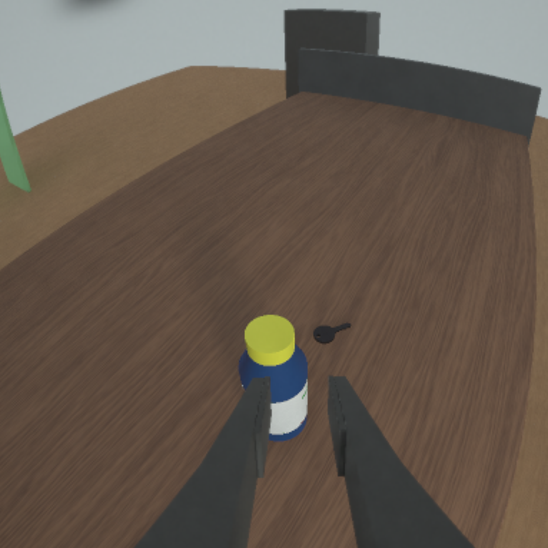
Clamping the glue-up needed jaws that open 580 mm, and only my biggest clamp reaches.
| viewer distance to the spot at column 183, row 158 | 693 mm |
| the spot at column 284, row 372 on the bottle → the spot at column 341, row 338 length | 143 mm |
